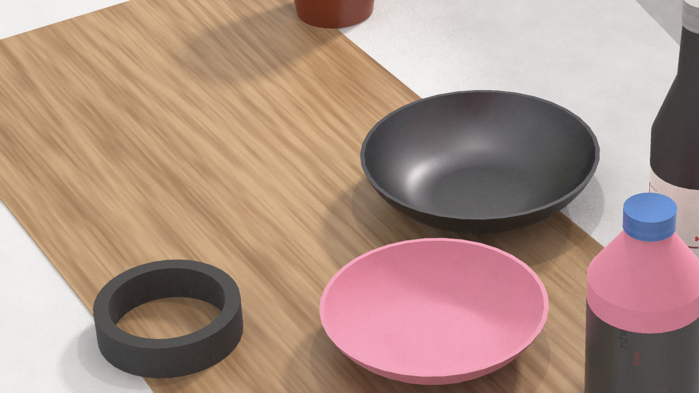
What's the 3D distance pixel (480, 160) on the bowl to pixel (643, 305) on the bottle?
346 mm
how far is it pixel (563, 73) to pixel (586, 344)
426 mm
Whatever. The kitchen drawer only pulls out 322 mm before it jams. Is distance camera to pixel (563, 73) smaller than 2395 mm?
Yes
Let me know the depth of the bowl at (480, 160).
1447 mm
